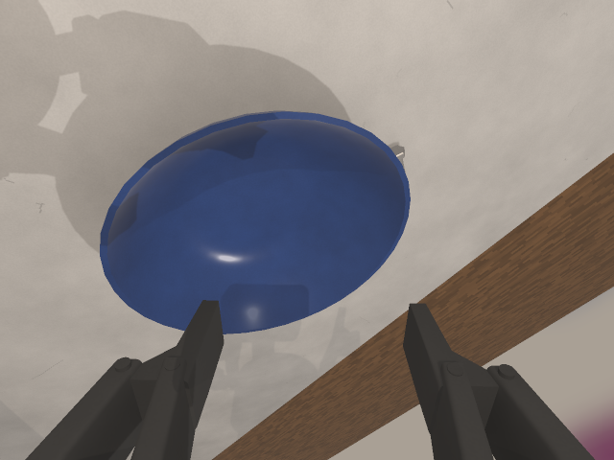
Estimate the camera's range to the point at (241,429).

The range from the camera to the point at (241,429) is 0.52 m.

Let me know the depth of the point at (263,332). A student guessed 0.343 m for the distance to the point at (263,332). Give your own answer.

The camera sees the point at (263,332) at a depth of 0.344 m.

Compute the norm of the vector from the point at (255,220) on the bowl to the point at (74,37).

Measured point to point, the point at (255,220) on the bowl and the point at (74,37) are 0.128 m apart.

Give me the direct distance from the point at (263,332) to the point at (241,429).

The segment joining the point at (263,332) and the point at (241,429) has a length of 0.264 m.

